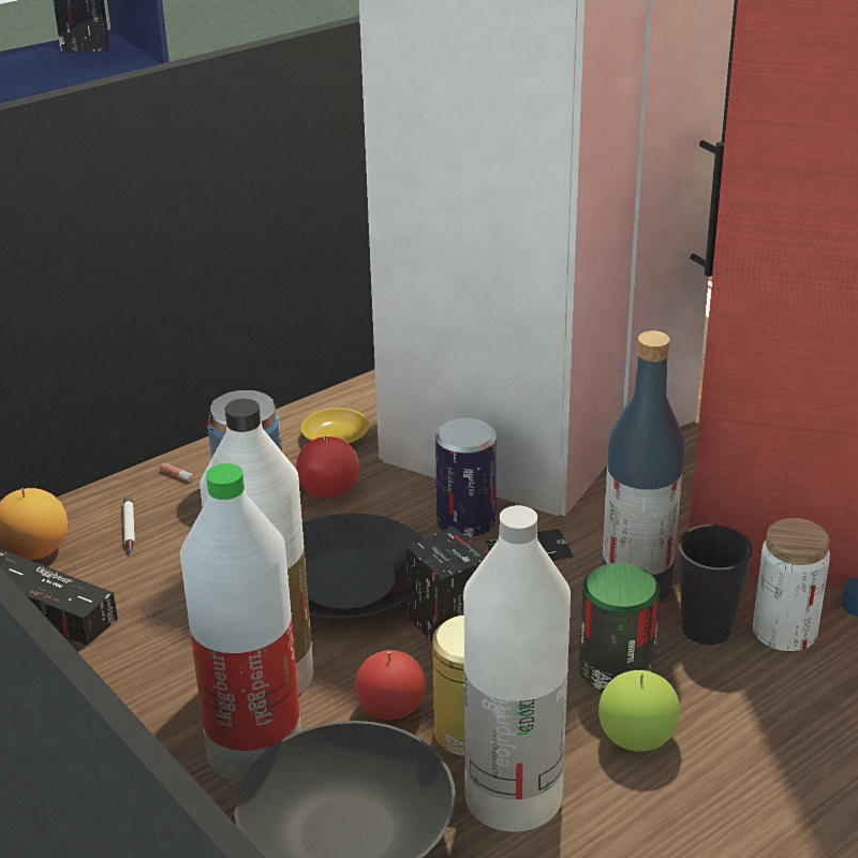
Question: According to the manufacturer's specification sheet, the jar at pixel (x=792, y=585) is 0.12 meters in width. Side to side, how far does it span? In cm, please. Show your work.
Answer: Actual span = 12.0 cm, as given
Answer: 12.0 cm
